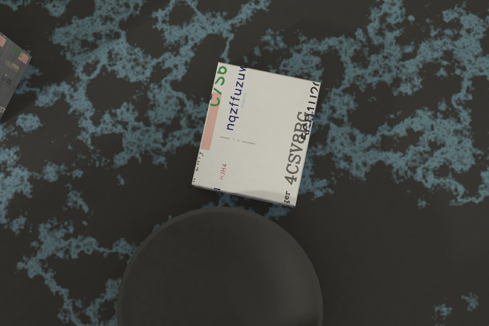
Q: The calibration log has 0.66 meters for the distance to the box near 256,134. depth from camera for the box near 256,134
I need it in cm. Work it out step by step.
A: Distance from the camera = 66.0 cm (as stated)
Answer: 66.0 cm
